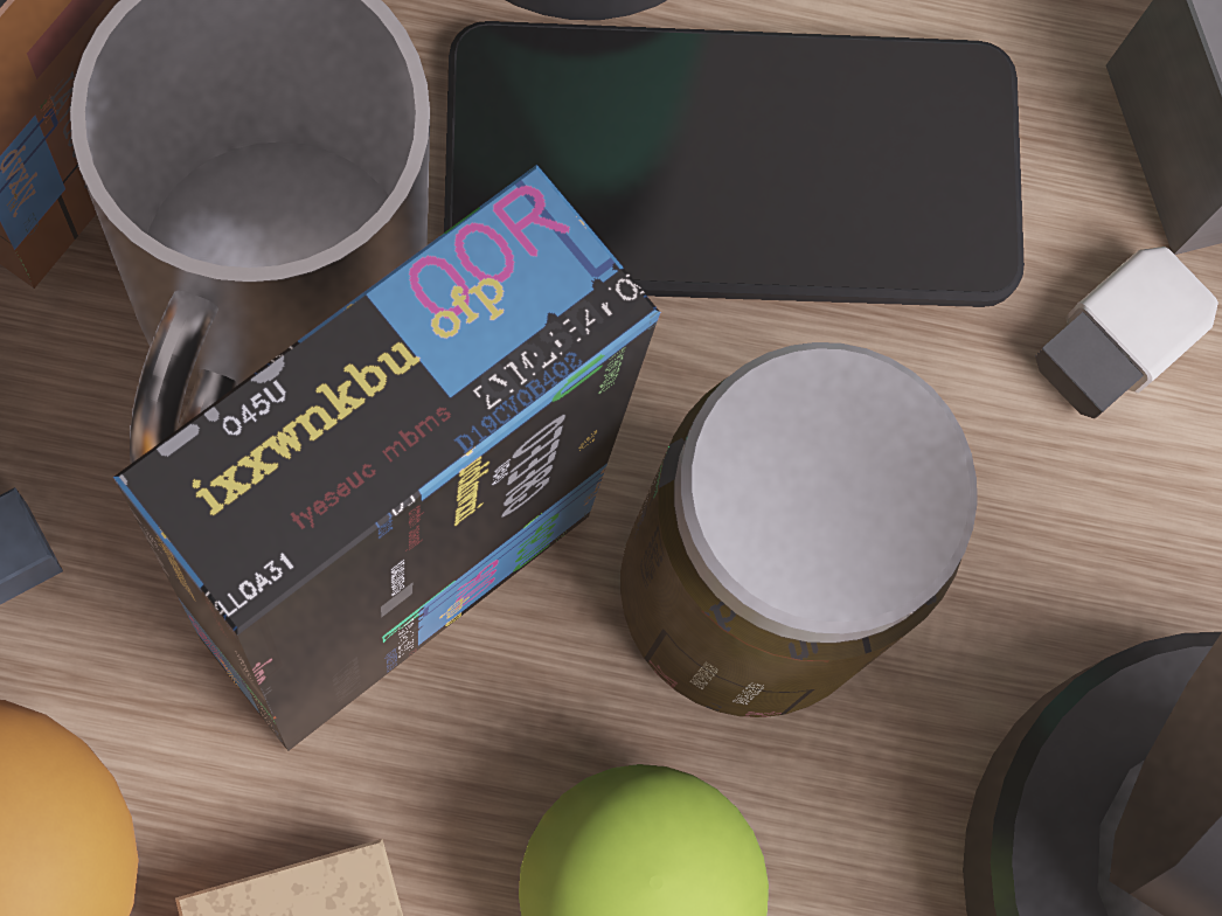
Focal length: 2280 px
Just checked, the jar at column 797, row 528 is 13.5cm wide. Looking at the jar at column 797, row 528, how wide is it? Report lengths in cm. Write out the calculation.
Real size ≈ 13.5 cm (given)
There's nothing to calculate: the width is 13.5 cm.
